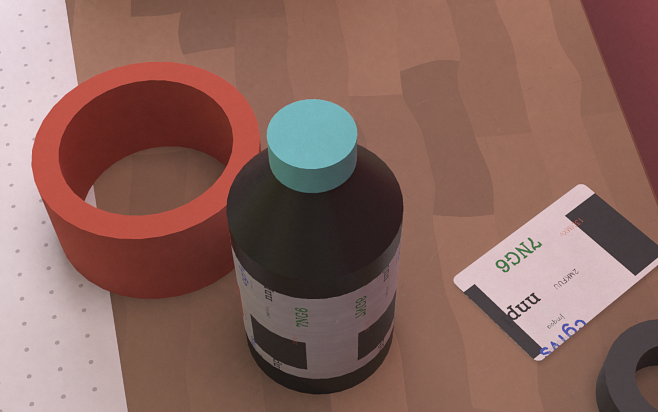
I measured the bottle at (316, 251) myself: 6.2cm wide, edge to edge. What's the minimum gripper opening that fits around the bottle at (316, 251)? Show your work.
True span ~ 6.2 cm (given)
There's nothing to calculate: the width is 6.2 cm.
